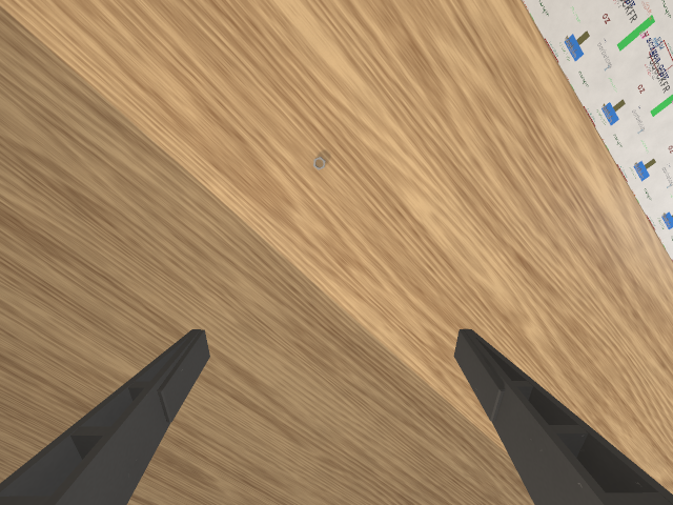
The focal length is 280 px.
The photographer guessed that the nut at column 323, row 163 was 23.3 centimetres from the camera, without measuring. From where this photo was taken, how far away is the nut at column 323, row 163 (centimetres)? 23.8 centimetres.
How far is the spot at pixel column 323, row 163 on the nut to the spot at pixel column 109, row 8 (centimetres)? 18.9 centimetres.
